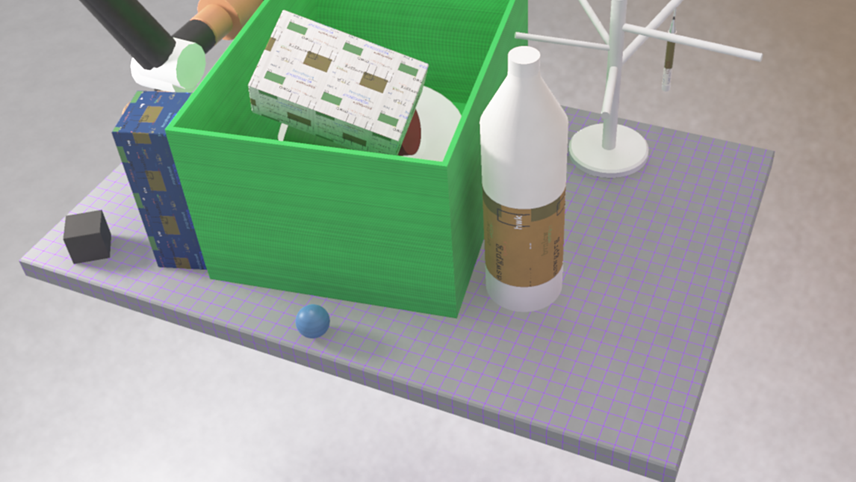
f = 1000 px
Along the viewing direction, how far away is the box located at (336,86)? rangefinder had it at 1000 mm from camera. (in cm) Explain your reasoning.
Depth ≈ 100.0 cm, as given
So the depth is 100.0 cm.
